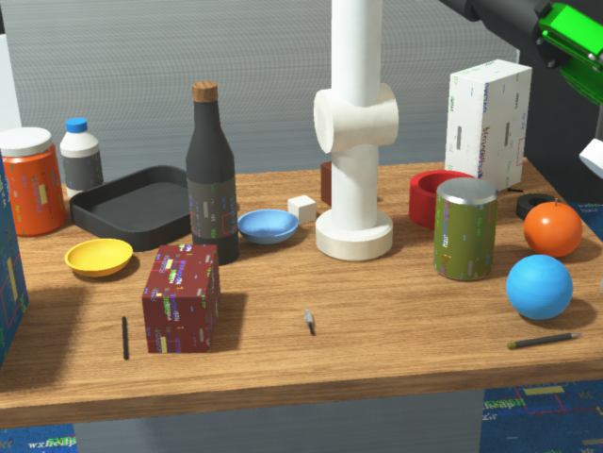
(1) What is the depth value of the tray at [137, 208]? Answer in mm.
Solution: 1262 millimeters
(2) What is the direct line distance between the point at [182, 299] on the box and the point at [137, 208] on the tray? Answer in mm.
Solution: 387 millimeters
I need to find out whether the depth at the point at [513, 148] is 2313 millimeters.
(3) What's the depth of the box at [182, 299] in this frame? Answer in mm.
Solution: 907 millimeters
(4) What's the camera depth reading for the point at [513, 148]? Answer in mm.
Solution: 1284 millimeters
